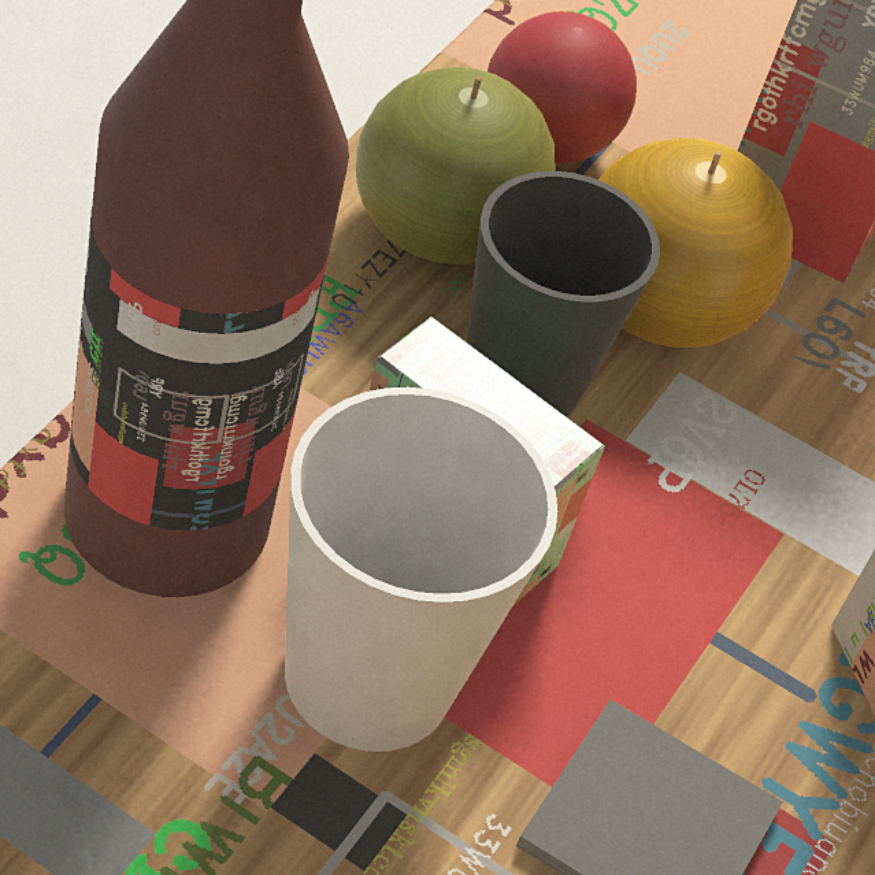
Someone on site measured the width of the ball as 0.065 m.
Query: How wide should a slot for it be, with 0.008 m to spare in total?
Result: It works out to 0.073 m.
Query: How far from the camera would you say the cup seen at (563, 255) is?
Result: 0.89 m from the camera.
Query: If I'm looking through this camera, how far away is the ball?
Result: It's 0.95 m away.
